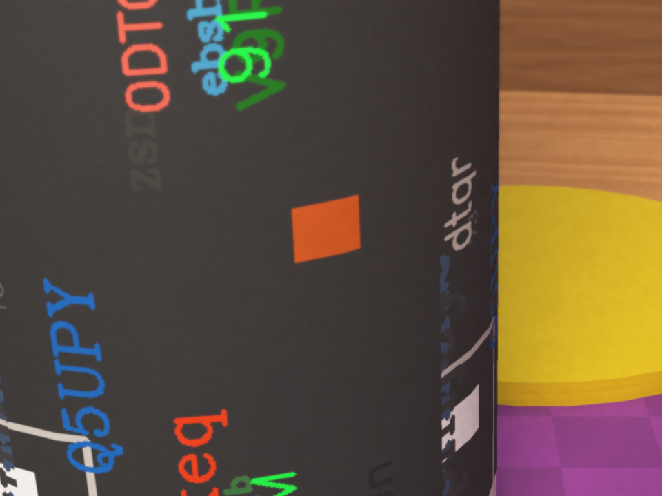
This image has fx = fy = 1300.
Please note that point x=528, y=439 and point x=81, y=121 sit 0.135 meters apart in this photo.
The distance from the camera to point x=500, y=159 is 0.411 meters.
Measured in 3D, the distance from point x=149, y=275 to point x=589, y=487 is 0.115 meters.
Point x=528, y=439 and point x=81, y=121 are 0.135 meters apart.
